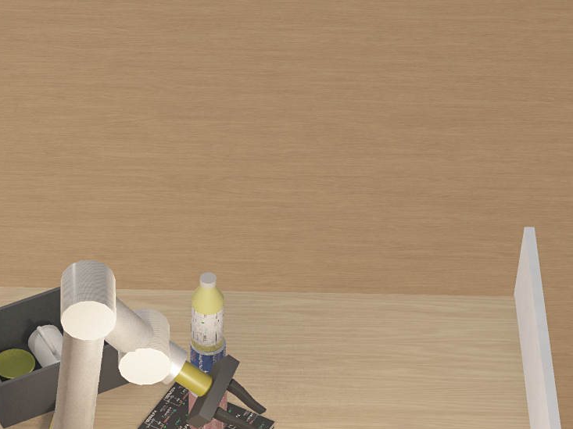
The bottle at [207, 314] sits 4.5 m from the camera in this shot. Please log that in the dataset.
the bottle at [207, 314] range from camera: 4.5 m
